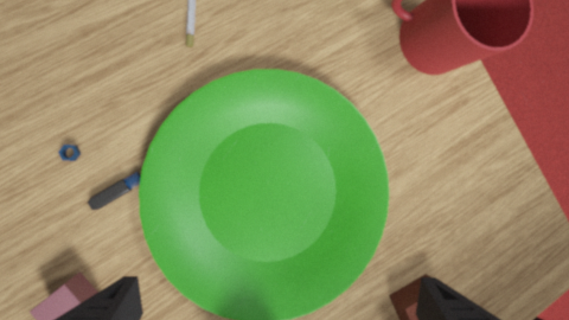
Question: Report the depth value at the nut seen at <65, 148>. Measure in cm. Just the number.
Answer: 34

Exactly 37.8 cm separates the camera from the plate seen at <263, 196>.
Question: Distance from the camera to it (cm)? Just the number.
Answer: 37.8

